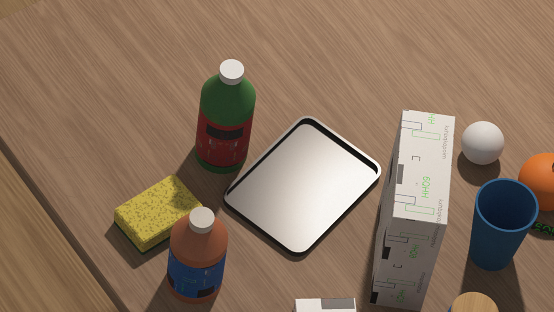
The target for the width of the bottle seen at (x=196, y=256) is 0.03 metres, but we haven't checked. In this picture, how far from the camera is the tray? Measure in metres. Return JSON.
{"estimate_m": 2.68}
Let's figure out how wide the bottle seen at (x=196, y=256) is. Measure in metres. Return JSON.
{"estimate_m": 0.07}
